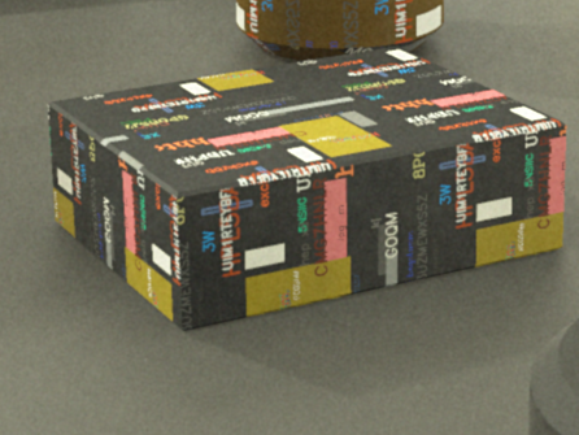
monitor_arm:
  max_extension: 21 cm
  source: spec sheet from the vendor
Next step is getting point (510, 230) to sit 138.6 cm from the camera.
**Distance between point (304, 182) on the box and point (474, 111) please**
Approx. 5.3 cm.

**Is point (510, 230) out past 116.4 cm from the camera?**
No.

